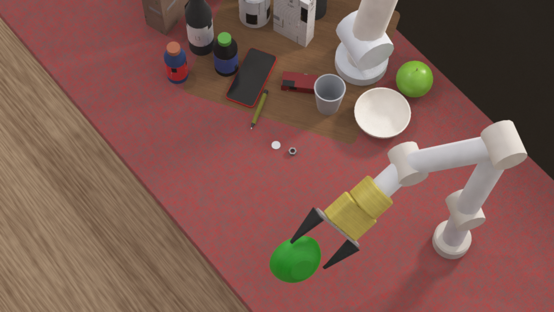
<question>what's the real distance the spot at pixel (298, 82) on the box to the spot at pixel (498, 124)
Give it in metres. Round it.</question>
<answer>I'd say 0.7 m.</answer>
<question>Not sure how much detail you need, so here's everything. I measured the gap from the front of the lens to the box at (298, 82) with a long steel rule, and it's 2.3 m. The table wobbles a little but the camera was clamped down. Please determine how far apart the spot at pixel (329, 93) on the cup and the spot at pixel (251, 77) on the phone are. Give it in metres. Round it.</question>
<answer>Straight line: 0.2 m.</answer>
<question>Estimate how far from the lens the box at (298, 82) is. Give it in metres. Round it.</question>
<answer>It's 2.3 m away.</answer>
